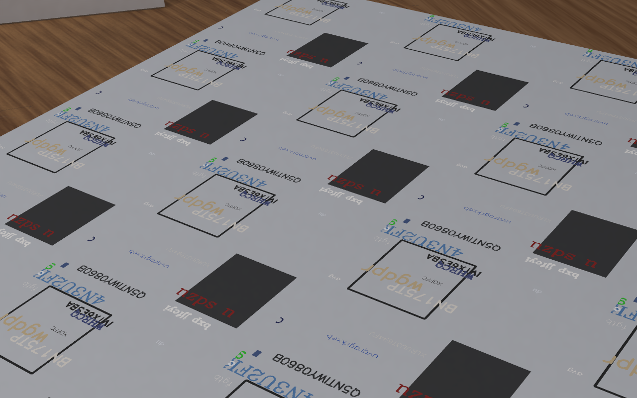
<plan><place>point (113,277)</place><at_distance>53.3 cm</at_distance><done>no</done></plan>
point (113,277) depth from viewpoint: 25.7 cm
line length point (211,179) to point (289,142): 3 cm
